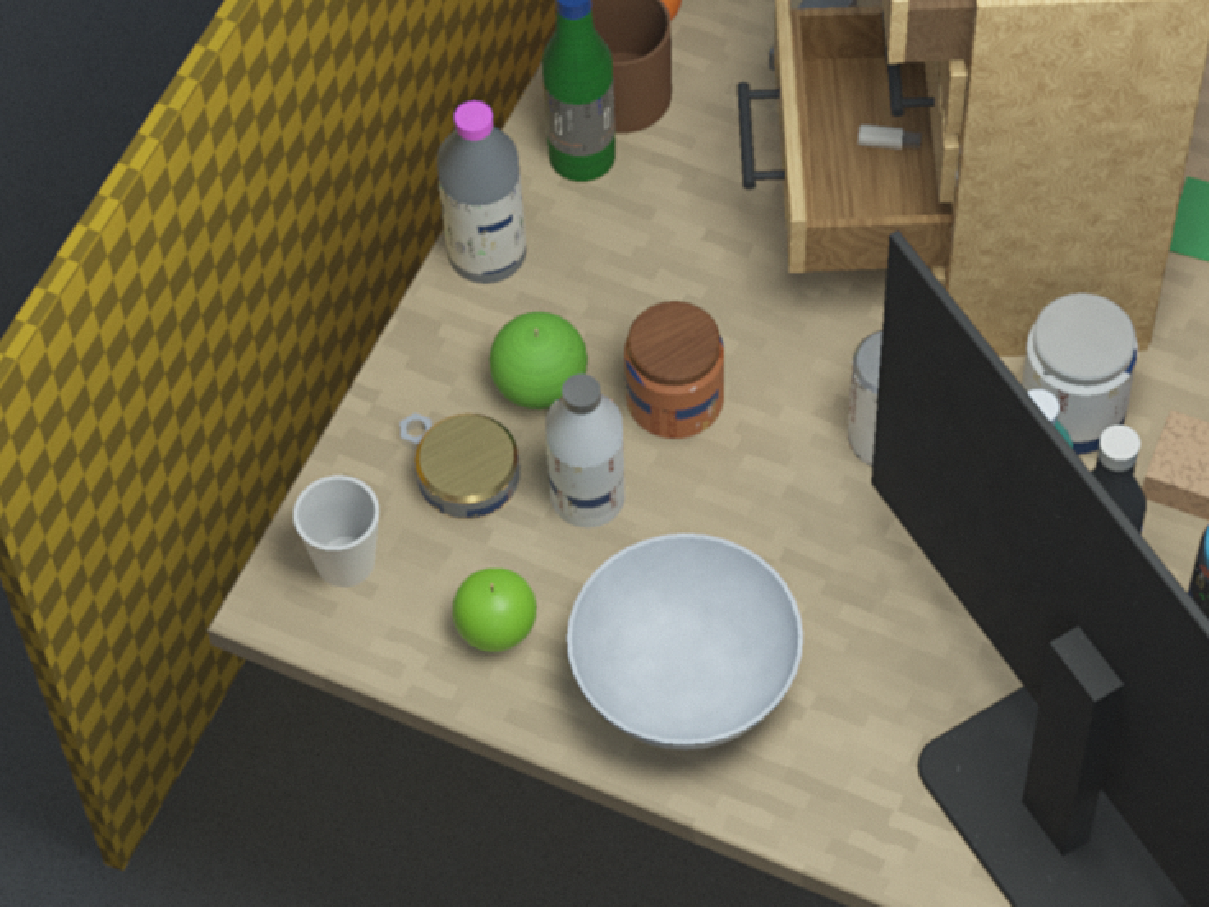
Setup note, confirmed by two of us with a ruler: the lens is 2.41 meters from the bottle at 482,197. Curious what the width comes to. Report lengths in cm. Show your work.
Distance ≈ 241.0 cm (from the question)
Endpoints: (440, 197), (520, 188)
Size in pixels = sqrt((520 - 440)^2 + (197 - 188)^2) = 81 px
Focal length ≈ 3450 px
Real size = distance * size in pixels / focal length = 241.0 * 81 / 3450 = 5.7 cm
